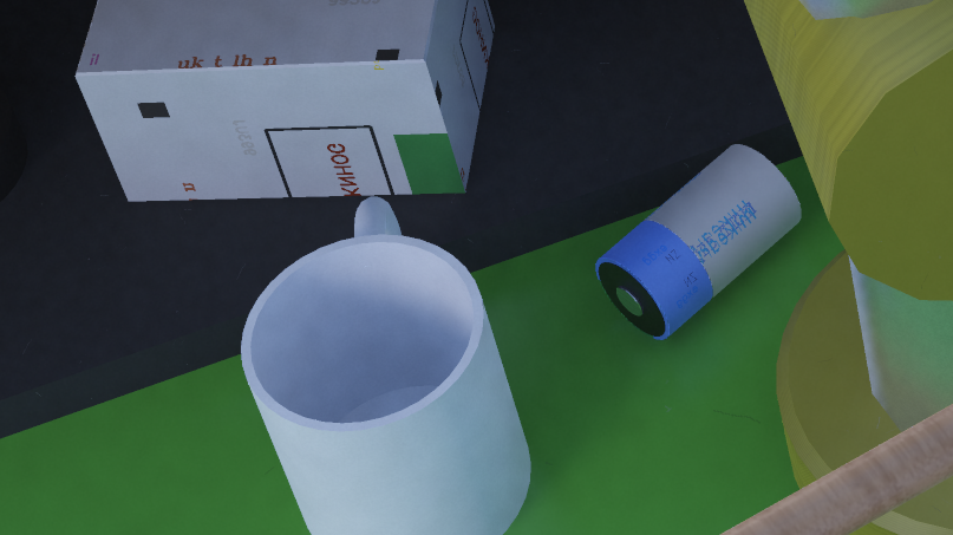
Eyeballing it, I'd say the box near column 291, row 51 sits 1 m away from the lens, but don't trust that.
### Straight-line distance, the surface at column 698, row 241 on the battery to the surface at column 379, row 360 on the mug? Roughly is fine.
~0.11 m

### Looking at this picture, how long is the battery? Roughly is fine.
~0.07 m

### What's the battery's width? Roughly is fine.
~0.03 m

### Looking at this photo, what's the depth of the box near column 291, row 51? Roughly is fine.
~0.97 m

